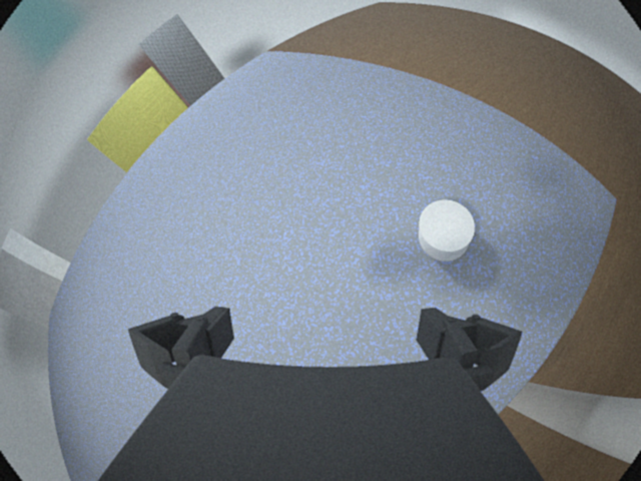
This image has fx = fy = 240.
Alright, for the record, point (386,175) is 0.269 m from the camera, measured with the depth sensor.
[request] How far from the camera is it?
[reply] 0.269 m
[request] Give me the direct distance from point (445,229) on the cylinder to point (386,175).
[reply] ~0.107 m
